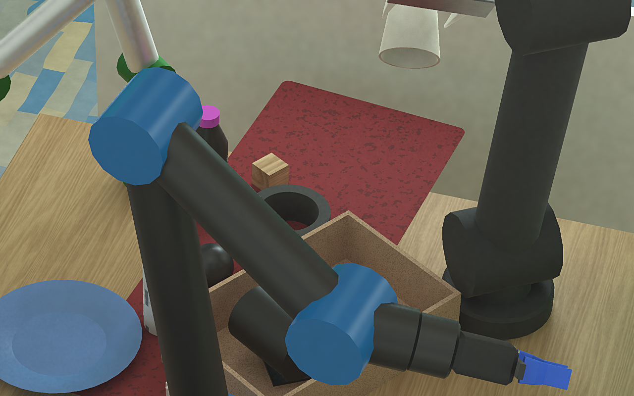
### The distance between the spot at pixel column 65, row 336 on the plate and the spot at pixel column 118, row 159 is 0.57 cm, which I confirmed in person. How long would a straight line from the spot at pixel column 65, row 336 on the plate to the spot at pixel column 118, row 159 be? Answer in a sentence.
I think there's been a mix-up: it looks like 0.57 m, not 0.57 cm.

